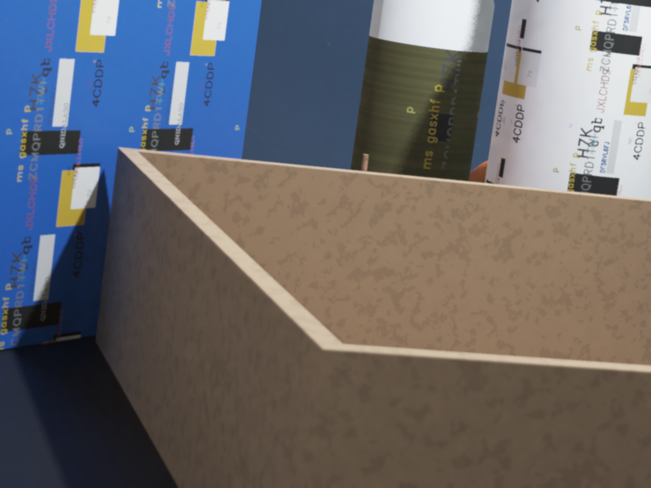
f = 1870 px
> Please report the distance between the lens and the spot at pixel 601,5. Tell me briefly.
The depth of the spot at pixel 601,5 is 806 mm.
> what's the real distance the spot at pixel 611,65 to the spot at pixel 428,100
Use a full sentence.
The 3D distance between the spot at pixel 611,65 and the spot at pixel 428,100 comes to 123 mm.
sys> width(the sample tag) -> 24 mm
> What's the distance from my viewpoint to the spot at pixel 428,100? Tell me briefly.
The spot at pixel 428,100 sits 909 mm from the camera.
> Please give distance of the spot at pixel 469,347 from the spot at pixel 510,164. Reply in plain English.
Straight-line distance, the spot at pixel 469,347 to the spot at pixel 510,164: 120 mm.
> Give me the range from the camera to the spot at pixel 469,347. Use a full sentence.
The camera depth at the spot at pixel 469,347 is 744 mm.
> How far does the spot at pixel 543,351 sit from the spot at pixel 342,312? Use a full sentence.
Measured in 3D, the distance from the spot at pixel 342,312 to the spot at pixel 543,351 is 87 mm.
